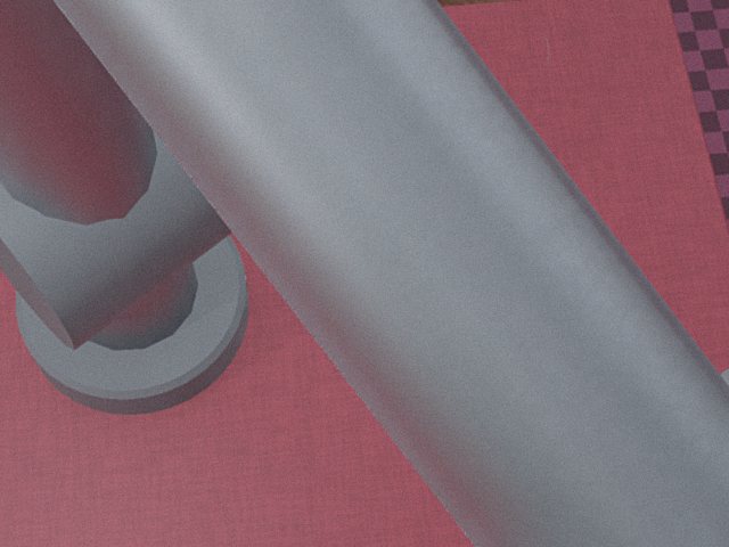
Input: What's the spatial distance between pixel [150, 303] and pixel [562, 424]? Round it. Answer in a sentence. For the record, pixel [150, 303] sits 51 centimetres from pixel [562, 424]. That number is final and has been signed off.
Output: I get 51 centimetres.
